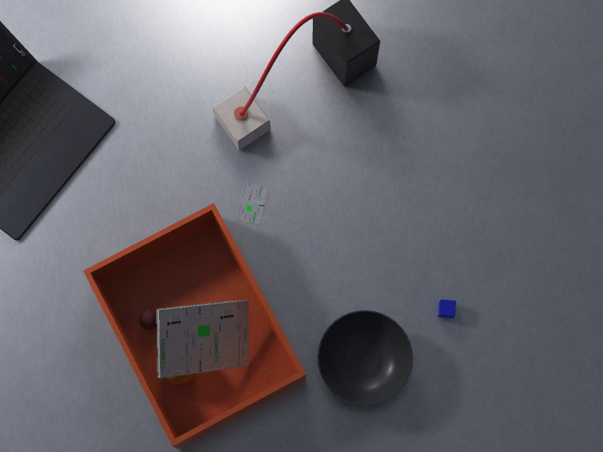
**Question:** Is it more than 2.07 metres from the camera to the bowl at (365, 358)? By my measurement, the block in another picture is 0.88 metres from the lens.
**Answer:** yes

